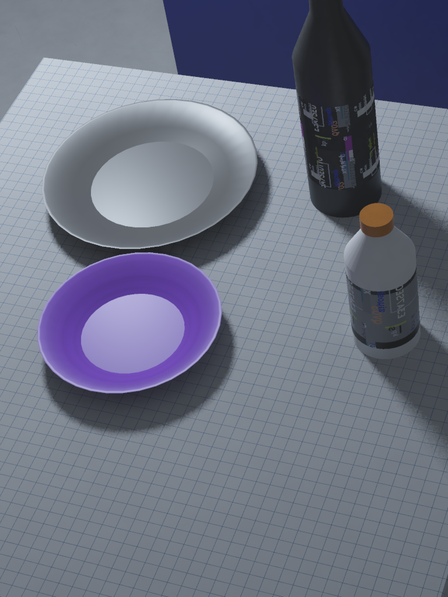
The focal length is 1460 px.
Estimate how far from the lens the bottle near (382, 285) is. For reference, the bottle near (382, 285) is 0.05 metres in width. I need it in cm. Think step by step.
True size = 5.0 cm (your figure)
Edges: (346, 284), (416, 277)
Size in pixels = √((416 - 346)² + (284 - 277)²) = 70 px
Distance = focal length × true size / size in pixels = 1460 × 5.0 / 70 = 104.3 cm
